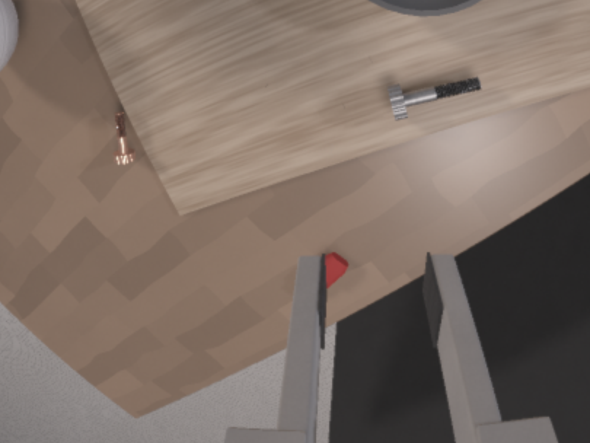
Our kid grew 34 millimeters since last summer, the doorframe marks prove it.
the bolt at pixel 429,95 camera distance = 229 millimeters
